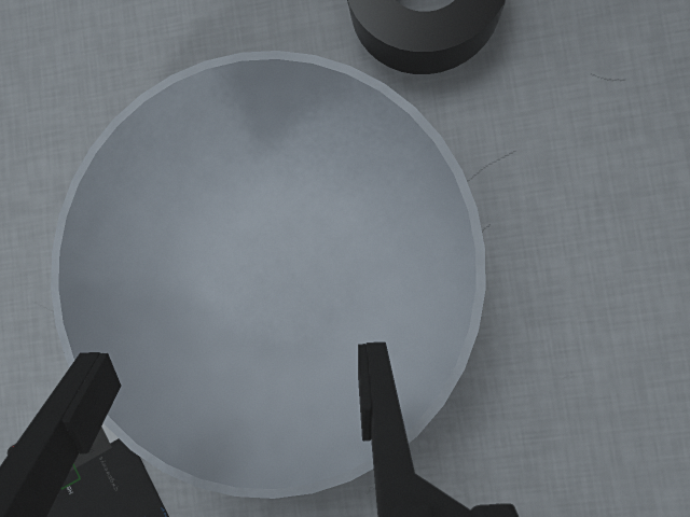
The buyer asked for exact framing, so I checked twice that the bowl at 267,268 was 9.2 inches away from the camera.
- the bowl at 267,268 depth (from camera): 9.2 inches.
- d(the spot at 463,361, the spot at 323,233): 3.7 inches.
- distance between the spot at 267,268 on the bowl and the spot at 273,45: 4.6 inches.
